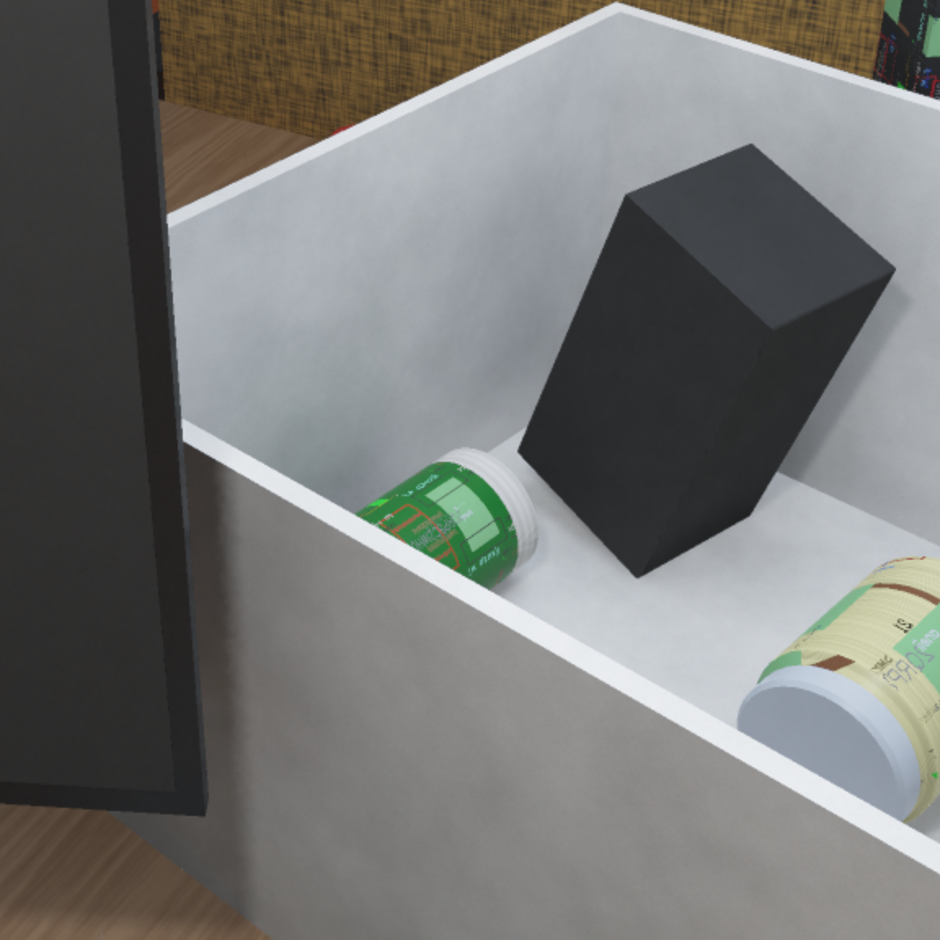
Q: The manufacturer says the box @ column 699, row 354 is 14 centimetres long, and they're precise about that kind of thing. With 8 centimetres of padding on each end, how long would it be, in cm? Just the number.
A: 30
